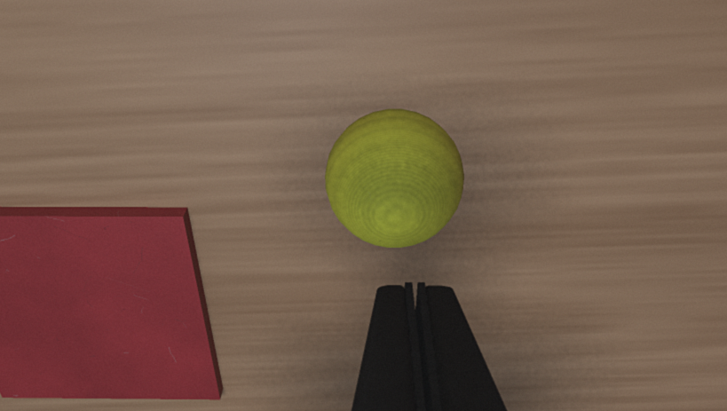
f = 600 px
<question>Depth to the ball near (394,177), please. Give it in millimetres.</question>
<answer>163</answer>
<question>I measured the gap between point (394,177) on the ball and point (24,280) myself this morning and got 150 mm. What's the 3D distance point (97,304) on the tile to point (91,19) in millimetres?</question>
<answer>107</answer>
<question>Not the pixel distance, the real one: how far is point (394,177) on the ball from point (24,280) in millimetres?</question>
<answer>150</answer>
